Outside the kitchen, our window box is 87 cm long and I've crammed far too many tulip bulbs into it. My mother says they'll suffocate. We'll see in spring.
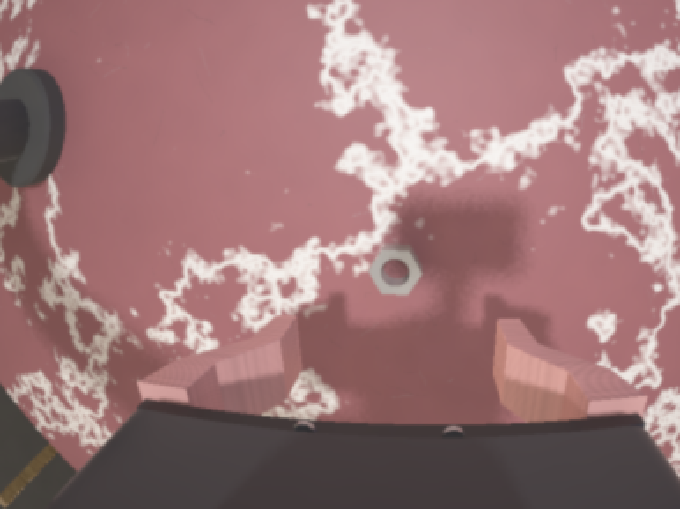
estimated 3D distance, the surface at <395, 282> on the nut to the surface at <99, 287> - 22.5 cm
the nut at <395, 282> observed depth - 24.6 cm
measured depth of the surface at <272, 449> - 8.5 cm
